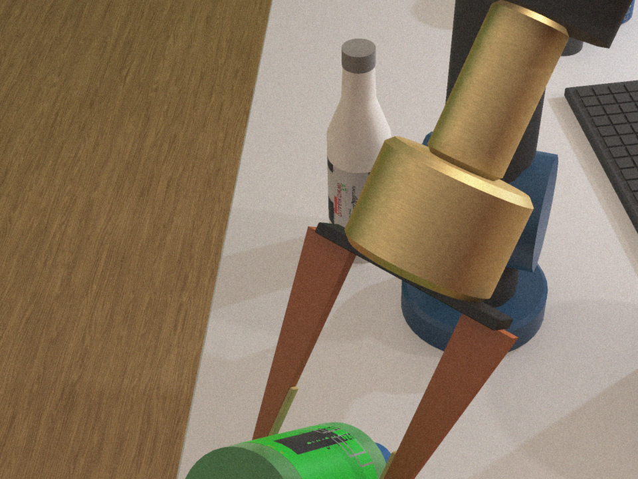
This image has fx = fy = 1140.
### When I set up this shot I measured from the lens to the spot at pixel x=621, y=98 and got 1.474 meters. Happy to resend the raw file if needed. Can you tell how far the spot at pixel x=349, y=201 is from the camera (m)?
About 1.223 meters

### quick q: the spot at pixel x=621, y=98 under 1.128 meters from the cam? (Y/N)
N

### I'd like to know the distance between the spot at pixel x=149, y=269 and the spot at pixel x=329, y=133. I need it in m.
About 1.723 meters

